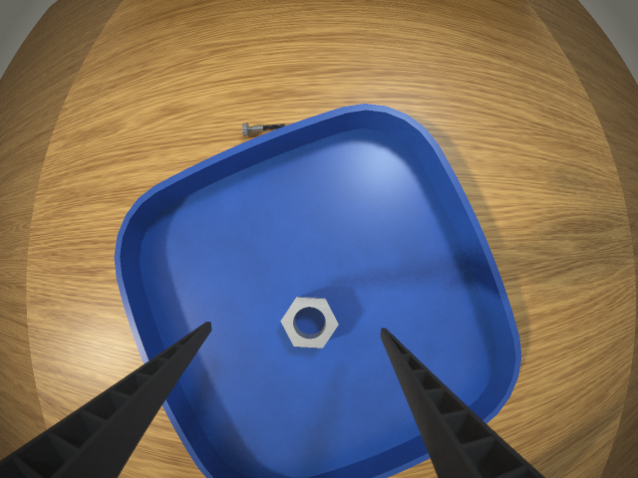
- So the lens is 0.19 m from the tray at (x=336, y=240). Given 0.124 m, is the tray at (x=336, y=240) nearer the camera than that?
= no
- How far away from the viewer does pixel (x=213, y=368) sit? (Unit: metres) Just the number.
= 0.174
